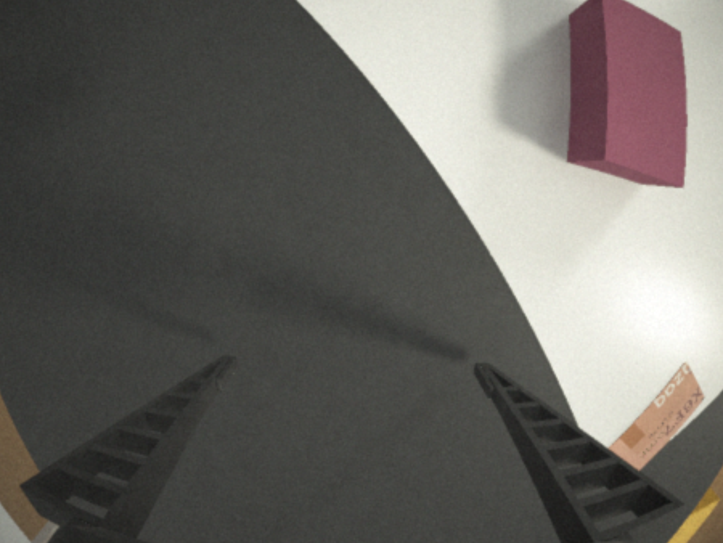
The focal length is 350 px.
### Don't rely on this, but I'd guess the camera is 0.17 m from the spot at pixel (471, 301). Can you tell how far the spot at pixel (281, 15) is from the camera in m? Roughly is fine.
0.11

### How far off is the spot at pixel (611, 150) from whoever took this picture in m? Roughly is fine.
0.09

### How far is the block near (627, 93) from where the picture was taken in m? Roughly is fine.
0.09

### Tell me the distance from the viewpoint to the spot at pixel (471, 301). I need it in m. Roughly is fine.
0.14

